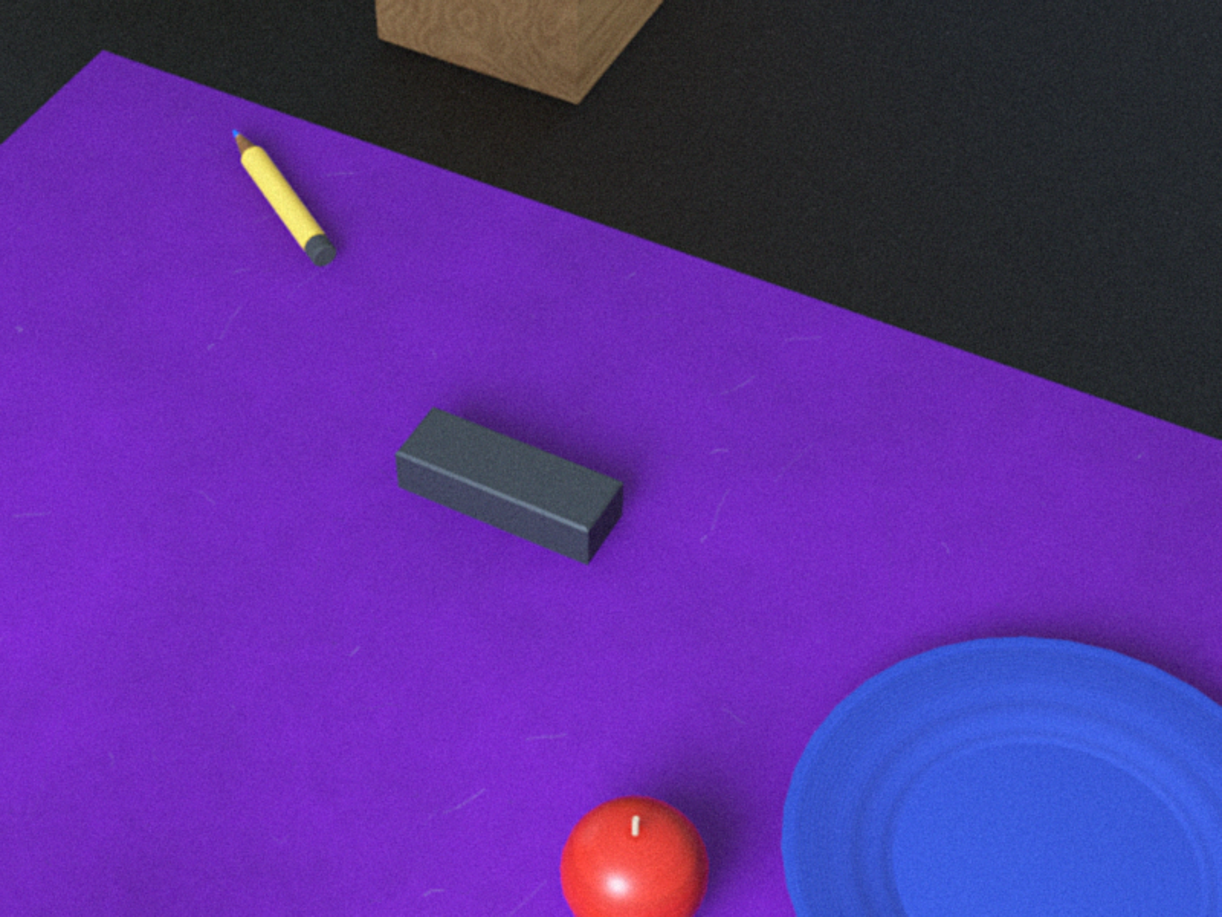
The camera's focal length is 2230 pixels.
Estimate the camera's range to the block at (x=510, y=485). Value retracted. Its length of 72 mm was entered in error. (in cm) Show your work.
Real size ≈ 10.8 cm
Edges: (405, 443), (613, 527)
Size in pixels = sqrt((613 - 405)^2 + (527 - 443)^2) = 224 px
Distance = focal length * real size / size in pixels = 2230 * 10.8 / 224 = 107.5 cm
